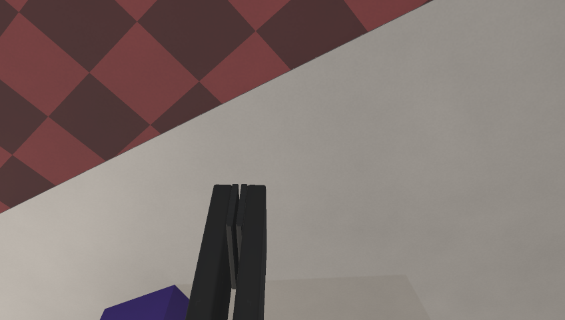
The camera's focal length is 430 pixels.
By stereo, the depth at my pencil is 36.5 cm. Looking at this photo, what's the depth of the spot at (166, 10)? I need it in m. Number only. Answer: 0.138
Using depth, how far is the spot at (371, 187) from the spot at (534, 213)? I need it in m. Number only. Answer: 0.069
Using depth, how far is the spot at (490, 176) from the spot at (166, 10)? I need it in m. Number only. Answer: 0.134
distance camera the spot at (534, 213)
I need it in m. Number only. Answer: 0.177
